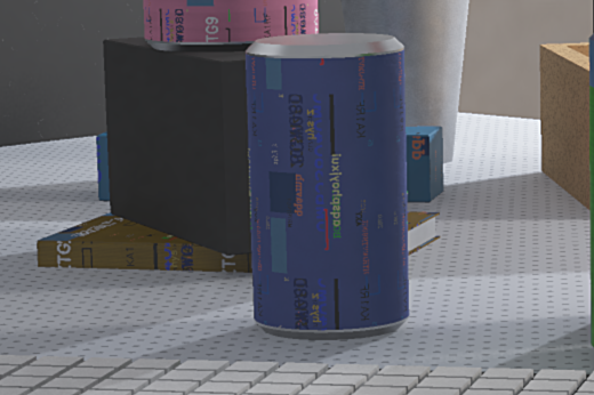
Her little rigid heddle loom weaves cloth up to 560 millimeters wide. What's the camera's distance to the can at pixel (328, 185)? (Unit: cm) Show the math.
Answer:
True span ≈ 6.4 cm
Edge pixels: (250, 188), (405, 184)
Span in pixels = √((405 - 250)² + (188 - 184)²) = 155 px
Focal length ≈ 2770 px
Distance = focal length · true span / span in pixels = 2770 · 6.4 / 155 = 114.4 cm
